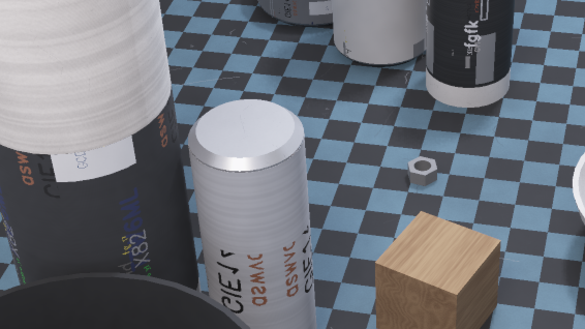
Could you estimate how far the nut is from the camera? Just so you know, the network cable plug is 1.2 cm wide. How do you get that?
True size: about 1.6 cm
Edges: (408, 171), (436, 171)
Size in pixels = 436 - 408 = 28 px
Focal length: about 1290 px
Distance = focal length * true size / size in pixels = 1290 * 1.6 / 28 = 73.7 cm
